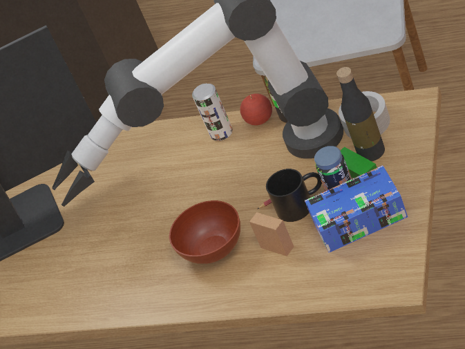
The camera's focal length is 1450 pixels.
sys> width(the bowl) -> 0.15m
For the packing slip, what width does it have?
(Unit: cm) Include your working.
True span ~ 15.0 cm, as given
Answer: 15.0 cm
